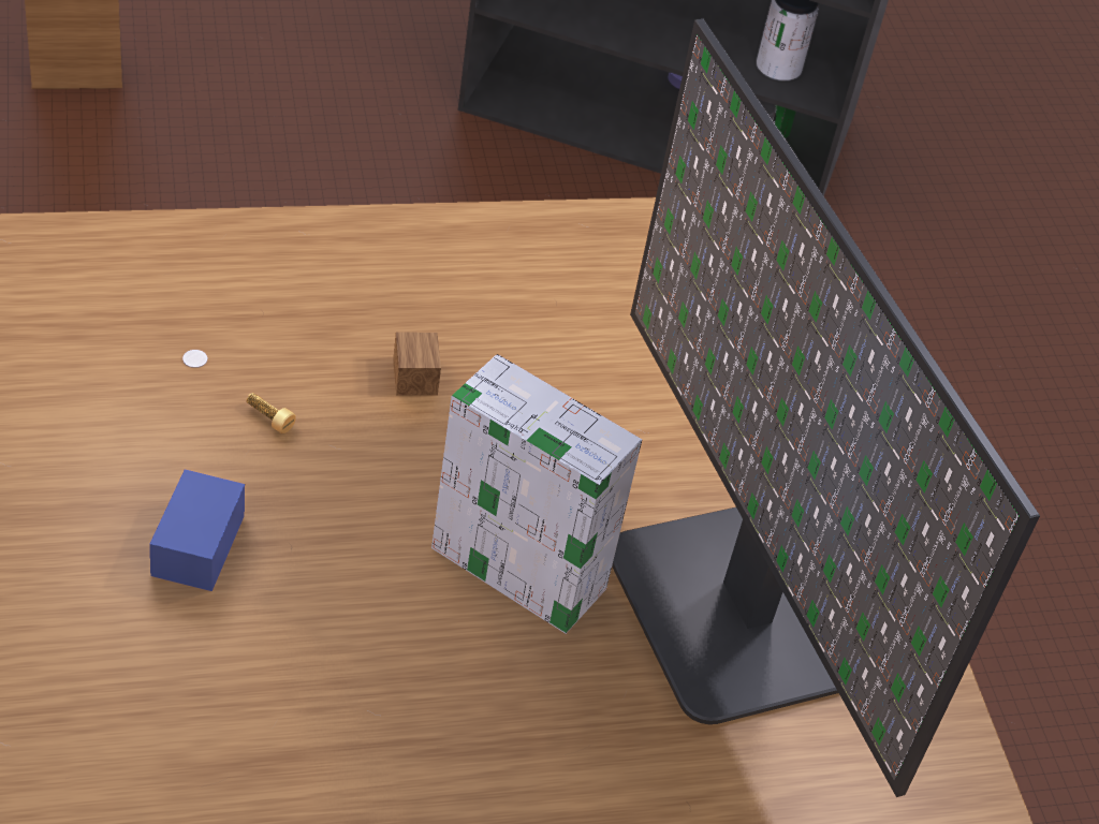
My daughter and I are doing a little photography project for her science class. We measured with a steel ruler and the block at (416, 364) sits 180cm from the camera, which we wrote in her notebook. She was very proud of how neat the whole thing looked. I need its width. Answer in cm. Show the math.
Depth: about 180.0 cm, as given
Edges: (394, 363), (440, 363)
Span in pixels = 440 - 394 = 46 px
Focal length: about 1940 px
Physical span = depth * span in pixels / focal length = 180.0 * 46 / 1940 = 4.3 cm
